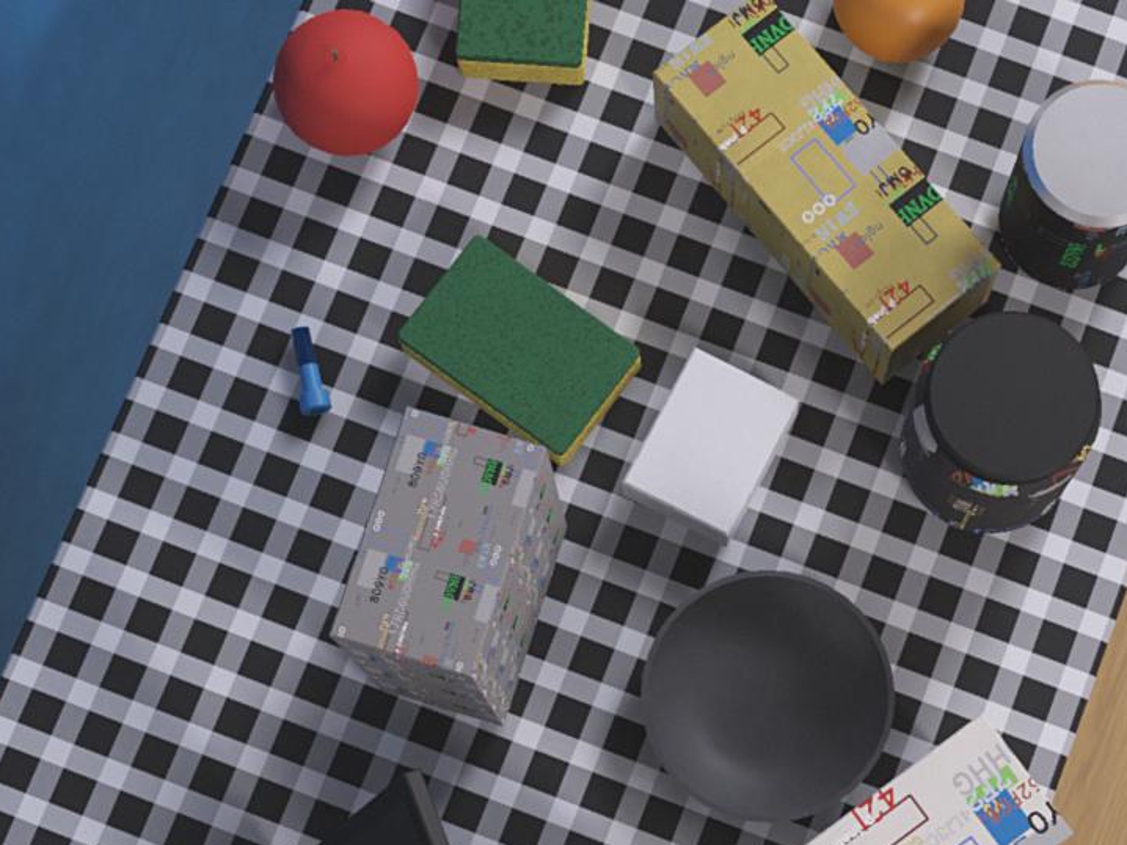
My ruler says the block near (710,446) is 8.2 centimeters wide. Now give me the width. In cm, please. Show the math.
Physical size = 8.2 cm (as stated)
So the width is 8.2 cm.
